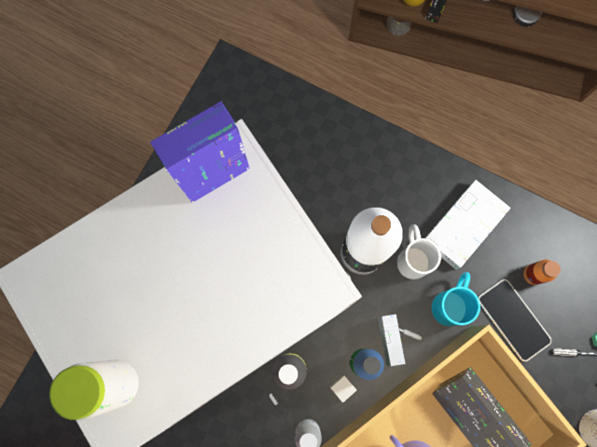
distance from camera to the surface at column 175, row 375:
80.8 cm
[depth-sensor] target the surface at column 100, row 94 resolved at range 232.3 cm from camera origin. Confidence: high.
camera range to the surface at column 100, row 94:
232.3 cm
